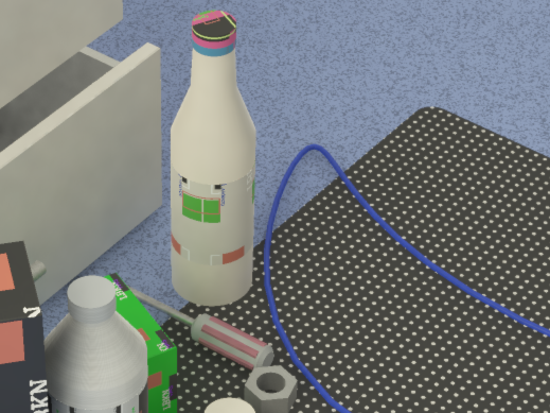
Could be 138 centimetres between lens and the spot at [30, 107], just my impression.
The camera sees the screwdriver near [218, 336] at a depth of 152 centimetres.
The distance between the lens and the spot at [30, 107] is 167 centimetres.
